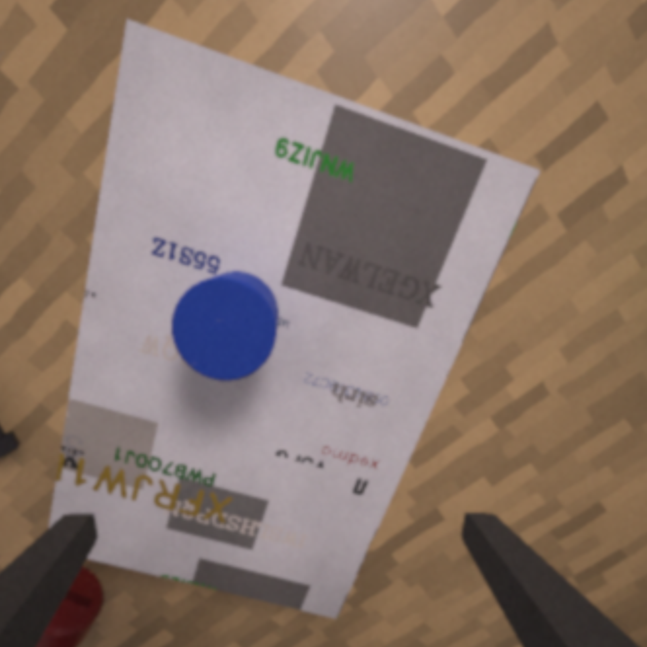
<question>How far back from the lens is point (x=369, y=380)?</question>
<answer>Around 157 mm.</answer>
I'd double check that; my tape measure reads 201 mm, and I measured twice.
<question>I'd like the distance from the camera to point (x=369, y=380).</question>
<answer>201 mm.</answer>
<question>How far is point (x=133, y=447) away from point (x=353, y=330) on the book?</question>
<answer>Around 131 mm.</answer>
